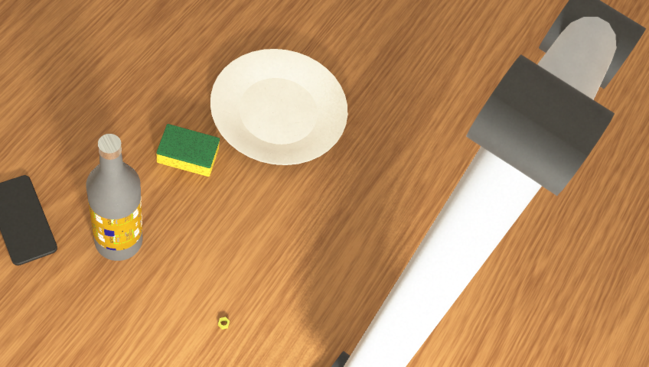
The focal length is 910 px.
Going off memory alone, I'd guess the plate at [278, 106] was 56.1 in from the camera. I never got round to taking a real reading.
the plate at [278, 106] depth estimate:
63.8 in
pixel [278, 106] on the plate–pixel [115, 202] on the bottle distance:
17.3 in
